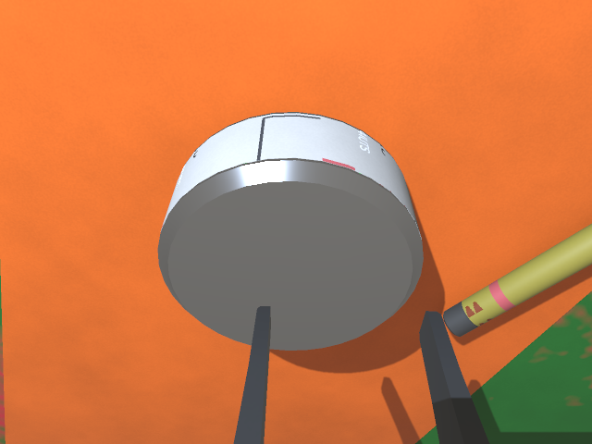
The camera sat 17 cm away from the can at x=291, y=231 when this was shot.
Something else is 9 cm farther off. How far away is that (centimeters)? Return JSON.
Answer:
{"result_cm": 26}
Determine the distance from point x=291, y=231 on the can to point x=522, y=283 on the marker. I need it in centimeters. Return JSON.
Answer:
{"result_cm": 12.5}
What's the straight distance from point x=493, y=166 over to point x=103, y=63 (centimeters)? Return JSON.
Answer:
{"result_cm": 15.6}
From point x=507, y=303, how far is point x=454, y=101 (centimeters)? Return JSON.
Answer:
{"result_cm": 10.7}
